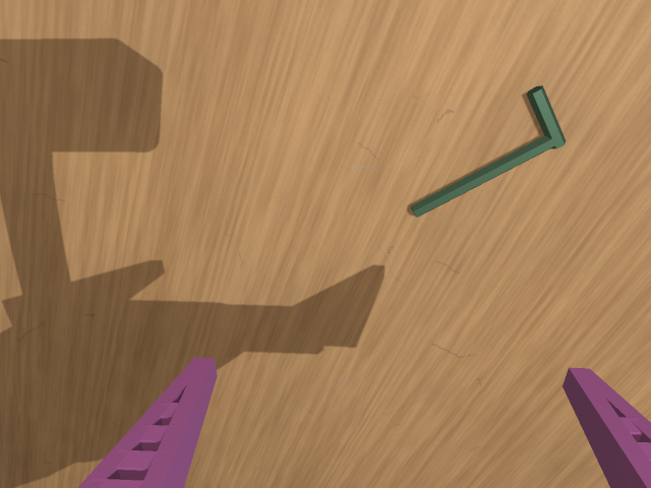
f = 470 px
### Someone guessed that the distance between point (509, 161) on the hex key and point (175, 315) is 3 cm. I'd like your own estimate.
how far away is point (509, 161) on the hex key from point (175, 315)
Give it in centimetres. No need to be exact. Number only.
16

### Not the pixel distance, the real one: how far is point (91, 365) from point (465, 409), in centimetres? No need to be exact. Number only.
19

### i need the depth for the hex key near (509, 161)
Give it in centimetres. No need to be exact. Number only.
17

